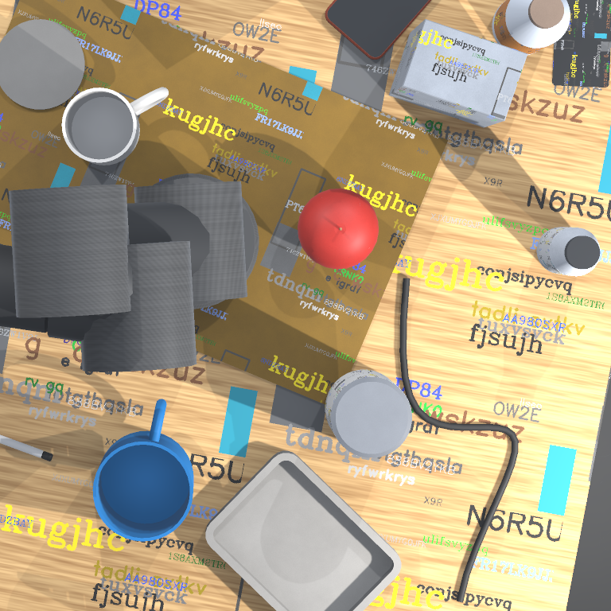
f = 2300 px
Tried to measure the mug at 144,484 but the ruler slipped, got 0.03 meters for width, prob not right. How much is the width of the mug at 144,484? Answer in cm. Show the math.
Depth ≈ 213.1 cm
Edge pixels: (106, 524), (183, 448)
Apparent span = √((183 - 106)² + (524 - 448)²) = 108 px
Physical span = depth × apparent span / focal length = 213.1 × 108 / 2300 = 10.0 cm
